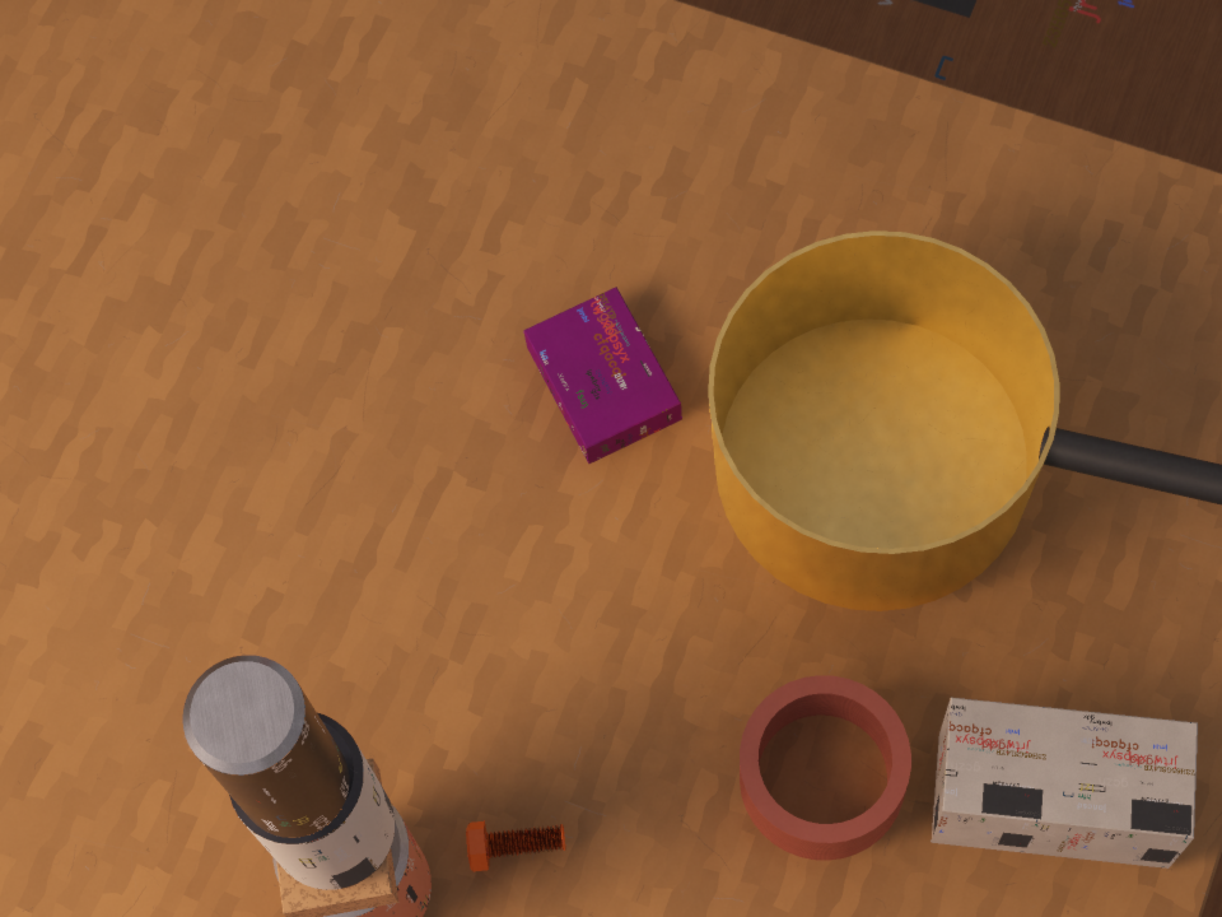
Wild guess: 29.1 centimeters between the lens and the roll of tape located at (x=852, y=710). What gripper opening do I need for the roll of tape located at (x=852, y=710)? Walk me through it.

Depth ≈ 134.8 cm
Edge pixels: (740, 767), (910, 767)
Apparent span = 910 - 740 = 170 px
Focal length ≈ 2380 px
Physical span = depth * apparent span / focal length = 134.8 * 170 / 2380 = 9.6 cm
